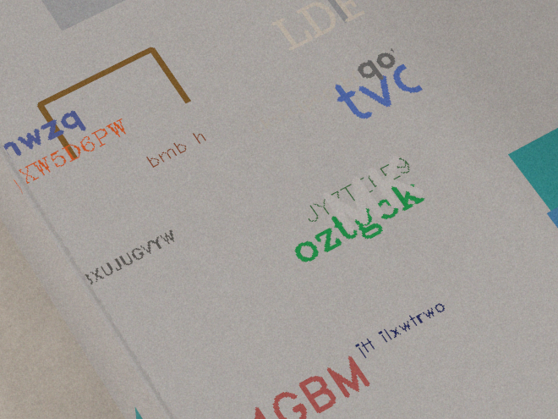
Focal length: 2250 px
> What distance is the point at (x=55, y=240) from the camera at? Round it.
Maybe 33 cm.
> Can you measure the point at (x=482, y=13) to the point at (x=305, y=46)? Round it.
Close to 3 cm.
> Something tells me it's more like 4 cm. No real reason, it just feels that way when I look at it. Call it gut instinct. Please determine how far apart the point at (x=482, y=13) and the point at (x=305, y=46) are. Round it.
Somewhere around 3 cm.
